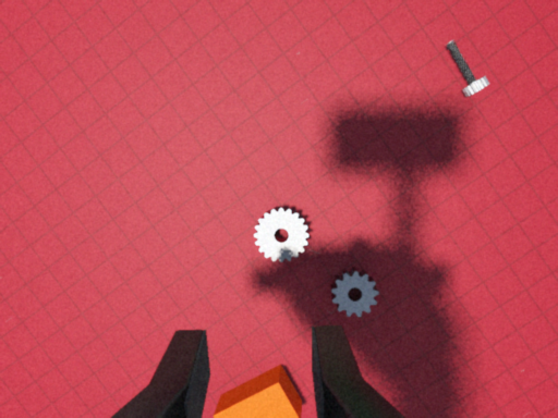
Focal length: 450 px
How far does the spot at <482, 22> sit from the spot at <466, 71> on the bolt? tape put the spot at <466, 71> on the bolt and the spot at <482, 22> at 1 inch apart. Based on your figure, 1 inch.
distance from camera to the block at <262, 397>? The camera is 8.2 inches from the block at <262, 397>.
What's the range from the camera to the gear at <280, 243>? It's 8 inches away.
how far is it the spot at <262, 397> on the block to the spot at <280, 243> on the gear 2.8 inches
